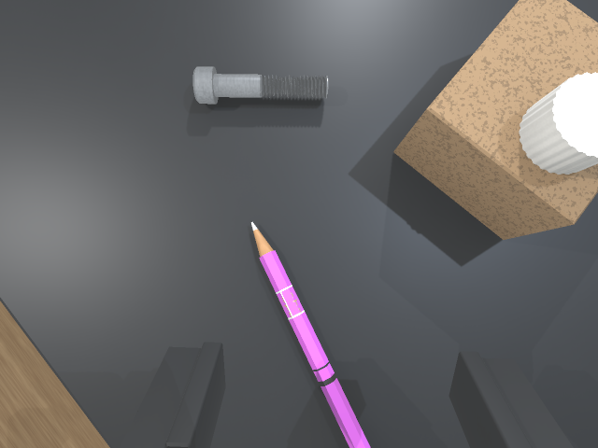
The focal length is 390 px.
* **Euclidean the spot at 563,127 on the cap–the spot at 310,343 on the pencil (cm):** 11.4
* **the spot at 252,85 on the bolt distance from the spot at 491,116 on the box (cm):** 9.5
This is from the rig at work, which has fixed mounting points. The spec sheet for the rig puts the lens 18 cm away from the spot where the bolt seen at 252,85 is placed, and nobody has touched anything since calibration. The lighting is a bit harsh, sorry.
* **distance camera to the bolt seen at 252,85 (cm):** 18
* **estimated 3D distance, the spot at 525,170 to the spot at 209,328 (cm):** 14.2
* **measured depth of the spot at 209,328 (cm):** 17.5
